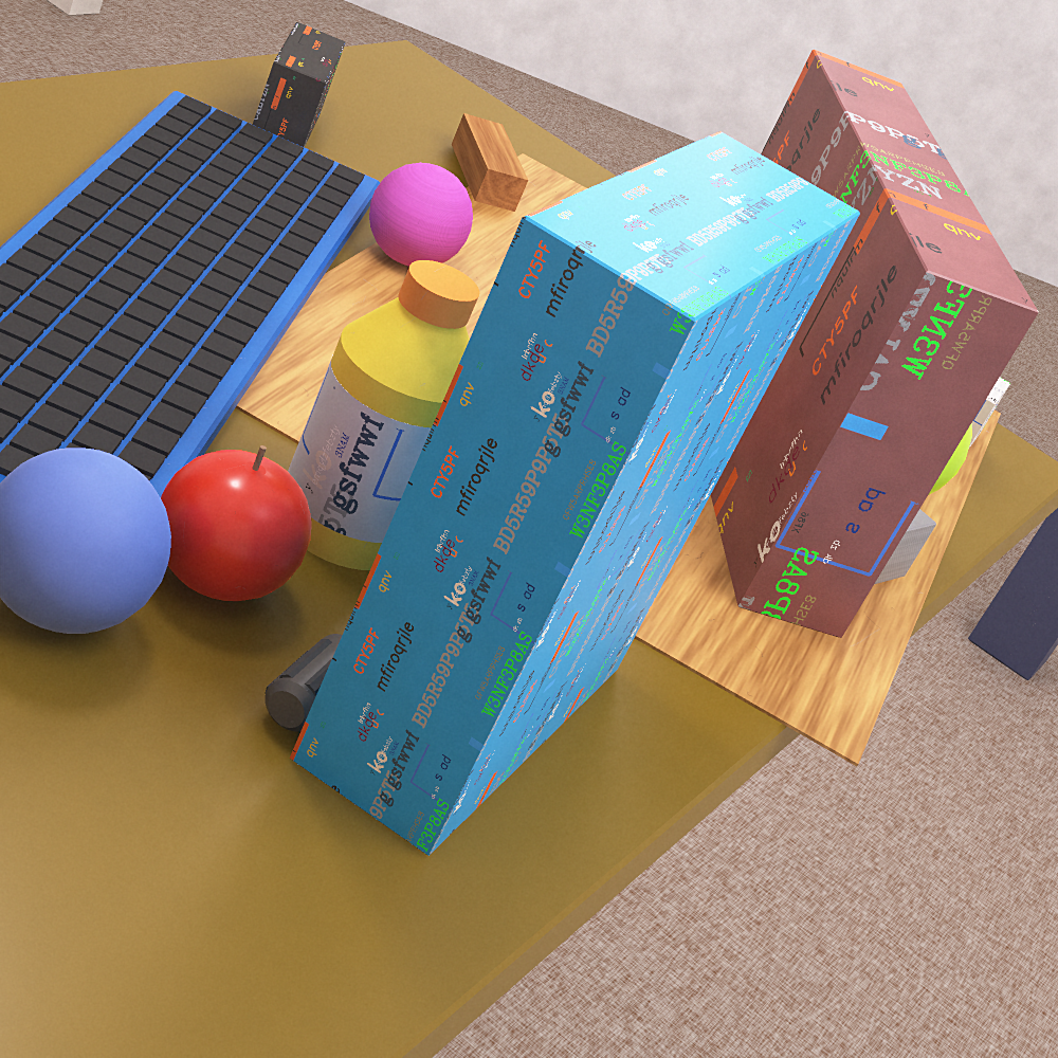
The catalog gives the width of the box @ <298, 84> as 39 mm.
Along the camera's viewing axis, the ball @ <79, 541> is 754 mm out.
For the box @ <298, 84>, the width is 39 mm.
